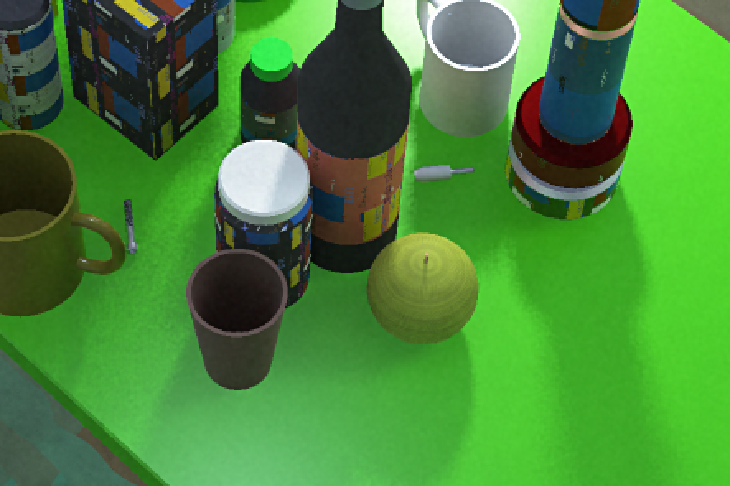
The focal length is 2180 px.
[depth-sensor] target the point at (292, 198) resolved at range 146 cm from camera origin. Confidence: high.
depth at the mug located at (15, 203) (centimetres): 159
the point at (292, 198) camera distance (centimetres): 146
